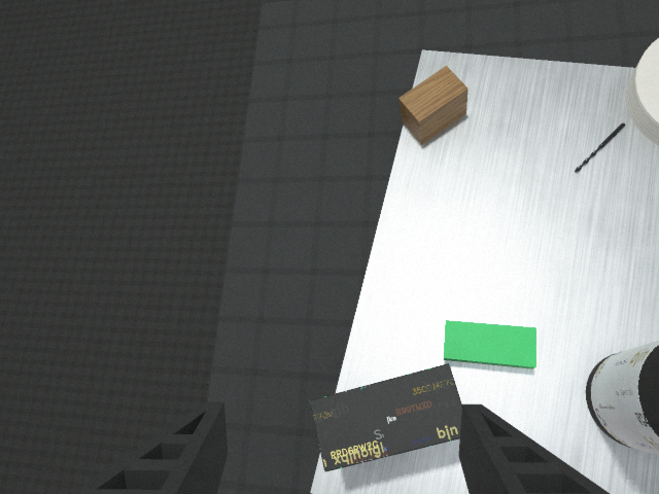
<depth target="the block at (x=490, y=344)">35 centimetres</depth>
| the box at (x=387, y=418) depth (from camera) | 30 centimetres |
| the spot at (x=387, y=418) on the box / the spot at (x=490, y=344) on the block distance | 10 centimetres |
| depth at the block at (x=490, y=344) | 35 centimetres |
